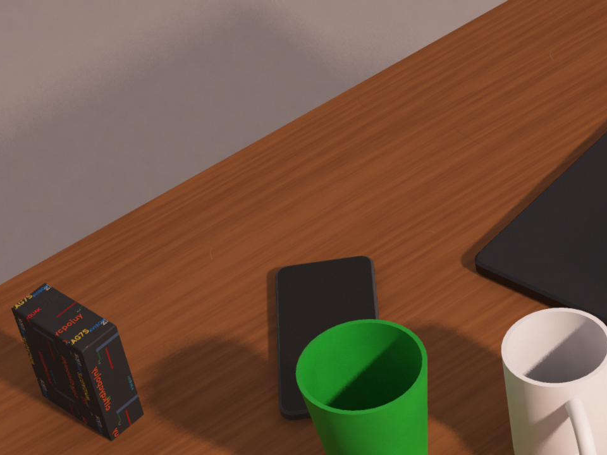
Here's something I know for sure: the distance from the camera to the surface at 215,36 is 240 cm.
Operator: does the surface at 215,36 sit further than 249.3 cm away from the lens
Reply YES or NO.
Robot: NO
